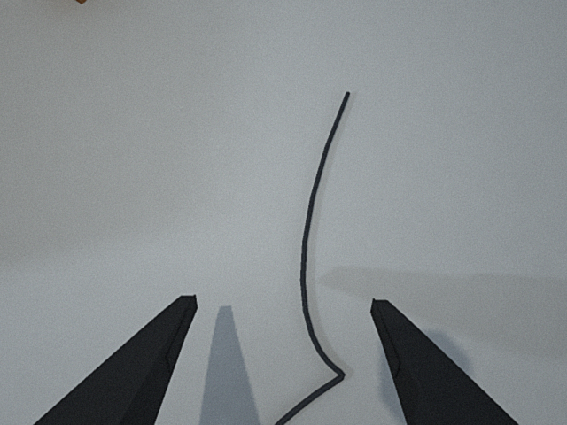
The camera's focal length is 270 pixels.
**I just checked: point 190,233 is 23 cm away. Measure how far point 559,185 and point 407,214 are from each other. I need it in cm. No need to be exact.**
About 13 cm.

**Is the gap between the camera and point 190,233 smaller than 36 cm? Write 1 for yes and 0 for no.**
1

